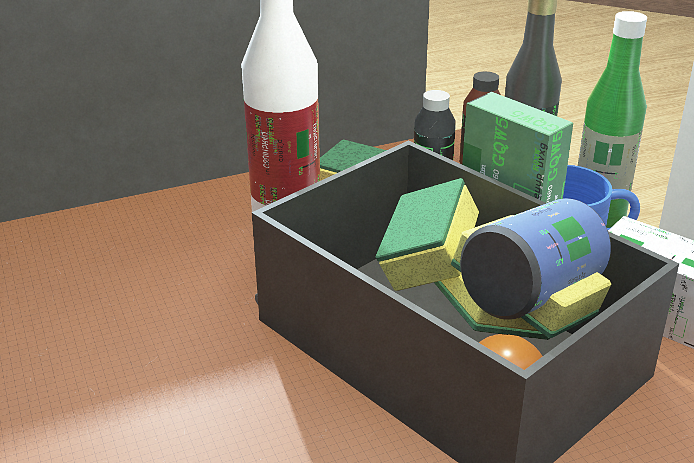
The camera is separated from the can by 67 centimeters.
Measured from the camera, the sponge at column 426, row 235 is 78 centimeters away.
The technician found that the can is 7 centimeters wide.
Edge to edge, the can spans 7 centimeters.
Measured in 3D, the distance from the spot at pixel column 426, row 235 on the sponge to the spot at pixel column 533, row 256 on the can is 13 centimeters.
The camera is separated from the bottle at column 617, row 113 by 99 centimeters.
